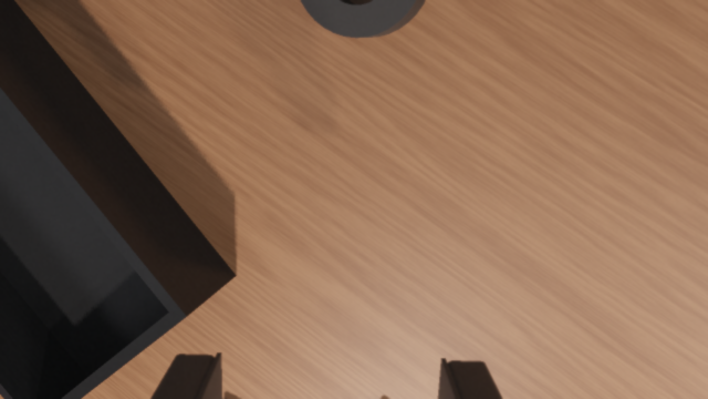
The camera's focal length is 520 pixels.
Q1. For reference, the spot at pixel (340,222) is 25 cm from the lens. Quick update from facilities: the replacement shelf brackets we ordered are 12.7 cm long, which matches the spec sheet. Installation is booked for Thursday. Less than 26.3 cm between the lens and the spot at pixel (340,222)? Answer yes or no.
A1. yes

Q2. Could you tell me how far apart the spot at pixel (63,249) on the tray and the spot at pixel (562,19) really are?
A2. 28.9 cm

